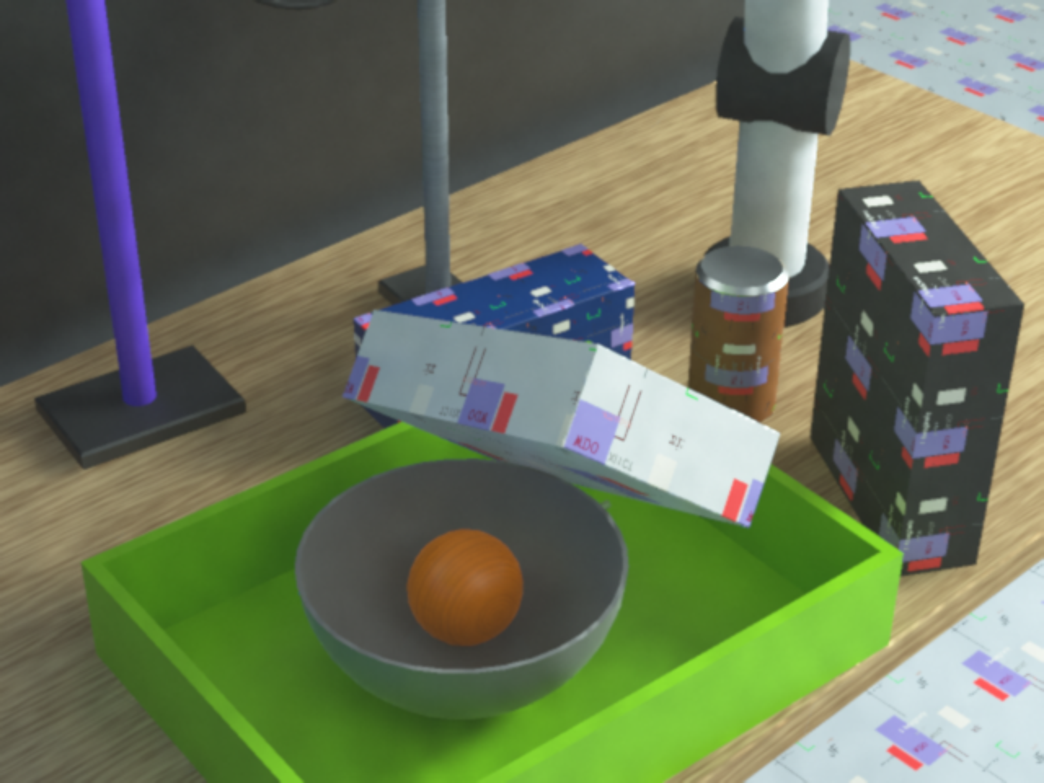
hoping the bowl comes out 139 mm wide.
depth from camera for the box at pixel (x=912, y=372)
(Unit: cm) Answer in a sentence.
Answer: Its depth is about 116.1 cm.
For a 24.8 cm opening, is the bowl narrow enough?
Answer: Yes.
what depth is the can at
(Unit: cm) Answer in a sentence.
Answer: It's 131.8 cm away.
